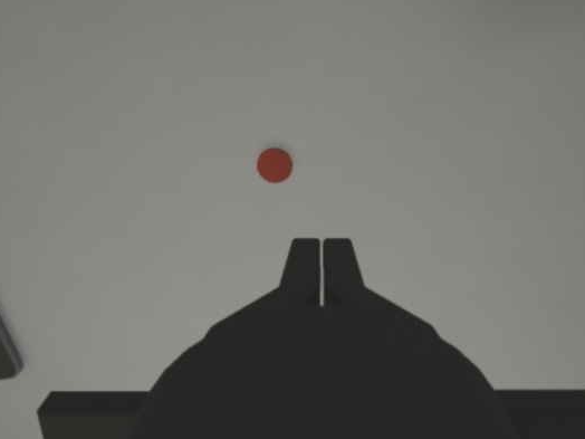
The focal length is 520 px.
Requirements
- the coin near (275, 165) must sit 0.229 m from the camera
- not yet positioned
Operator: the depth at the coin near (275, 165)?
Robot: About 0.315 m.
